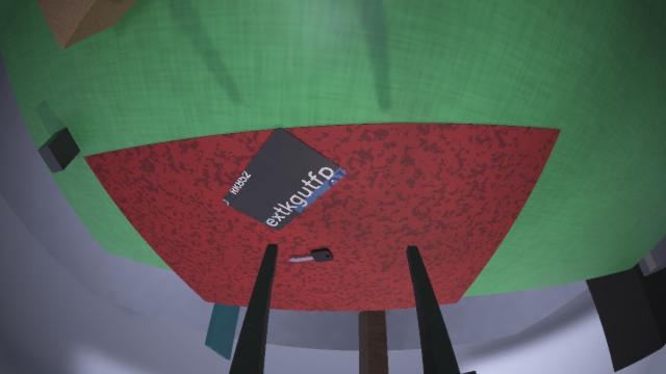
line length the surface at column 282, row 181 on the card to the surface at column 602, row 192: 31.9 cm
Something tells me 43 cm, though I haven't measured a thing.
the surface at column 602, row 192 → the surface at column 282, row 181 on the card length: 31.9 cm
